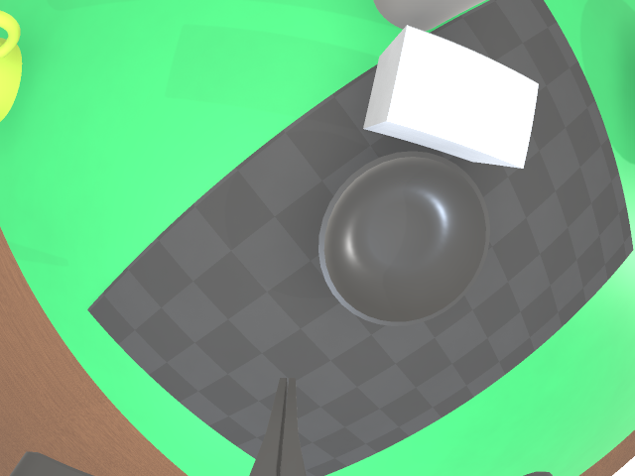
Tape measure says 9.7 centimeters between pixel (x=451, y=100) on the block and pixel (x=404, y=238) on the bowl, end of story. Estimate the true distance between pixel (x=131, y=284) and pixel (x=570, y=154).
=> 35.4 centimeters
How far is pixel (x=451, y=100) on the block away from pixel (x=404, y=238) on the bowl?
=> 9.7 centimeters
